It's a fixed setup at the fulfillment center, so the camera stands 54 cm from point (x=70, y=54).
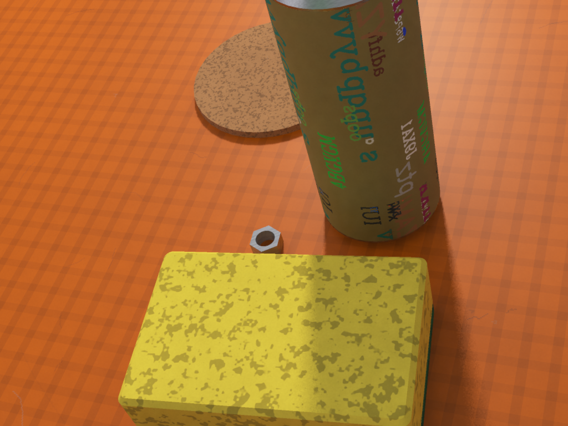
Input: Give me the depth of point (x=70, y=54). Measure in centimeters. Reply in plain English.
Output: 54 centimetres from the camera.
